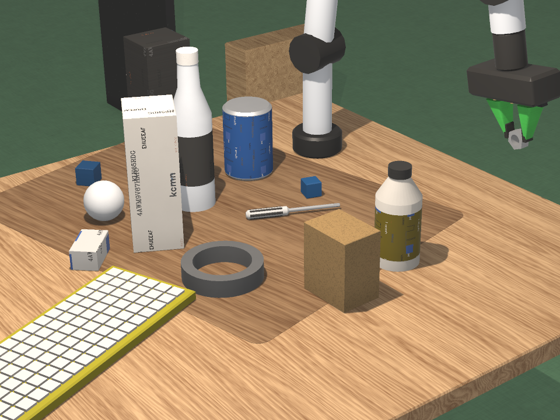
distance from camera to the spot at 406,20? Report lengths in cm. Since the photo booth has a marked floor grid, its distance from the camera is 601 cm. The camera is 601 cm from the spot at 406,20.
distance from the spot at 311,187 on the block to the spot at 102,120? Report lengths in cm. 287 cm
